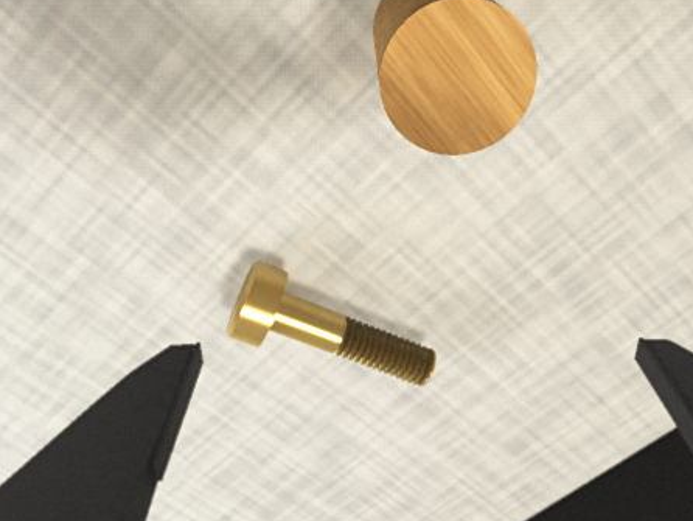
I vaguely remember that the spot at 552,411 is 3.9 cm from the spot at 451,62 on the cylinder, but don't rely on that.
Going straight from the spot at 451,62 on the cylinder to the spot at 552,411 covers 23.8 cm.
